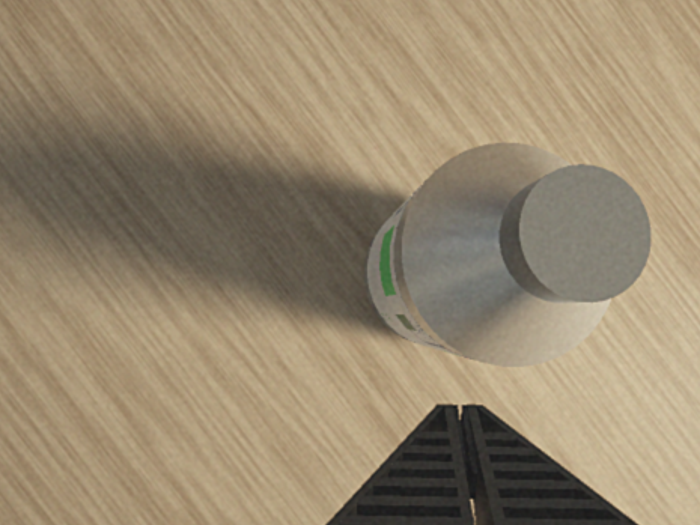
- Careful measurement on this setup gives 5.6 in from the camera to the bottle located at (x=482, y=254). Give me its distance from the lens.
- 5.6 in
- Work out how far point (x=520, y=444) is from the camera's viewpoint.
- 4.4 in
